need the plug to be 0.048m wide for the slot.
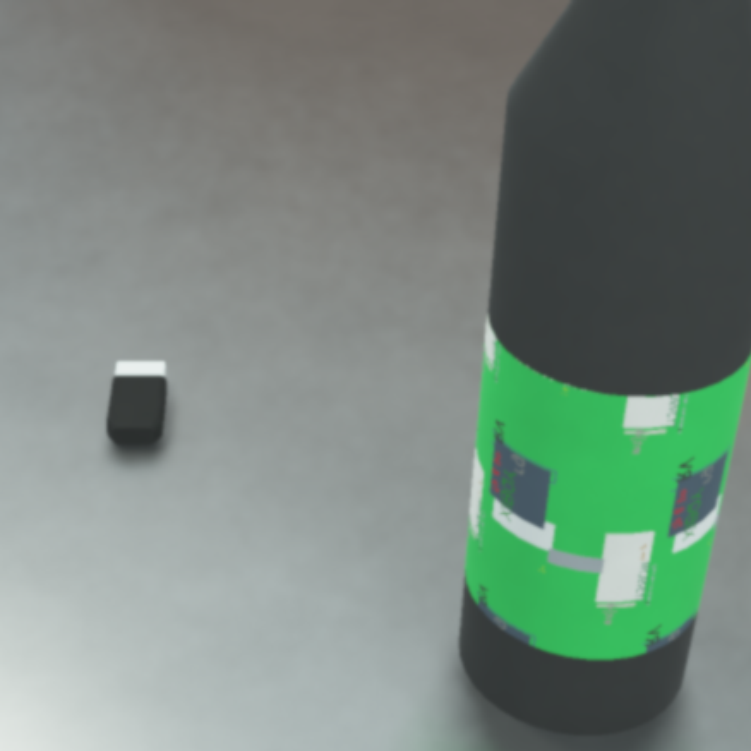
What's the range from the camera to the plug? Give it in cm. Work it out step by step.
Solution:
Actual size ≈ 2.5 cm
Edge pixels: (110, 402), (165, 402)
Size in pixels = 165 − 110 = 55 px
Focal length ≈ 1570 px
Depth = focal length × actual size / size in pixels = 1570 × 2.5 / 55 = 71.4 cm
